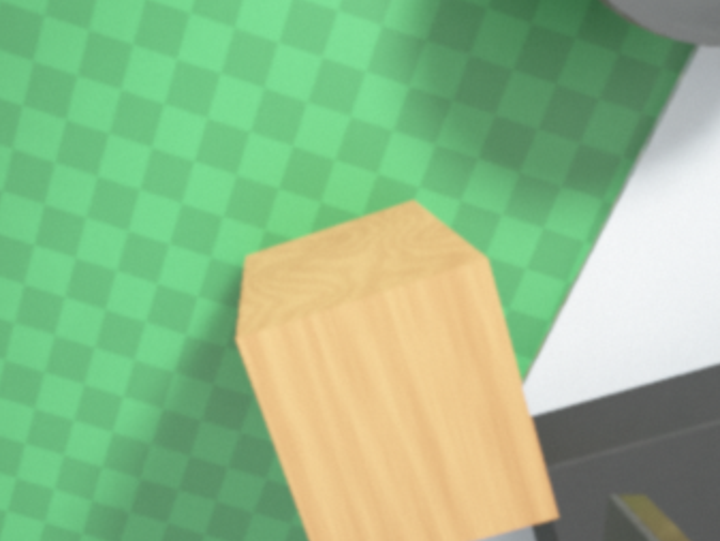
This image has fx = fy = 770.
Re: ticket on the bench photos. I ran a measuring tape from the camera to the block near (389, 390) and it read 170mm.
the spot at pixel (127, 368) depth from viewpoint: 246mm
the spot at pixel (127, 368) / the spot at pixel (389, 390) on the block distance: 113mm
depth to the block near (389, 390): 170mm
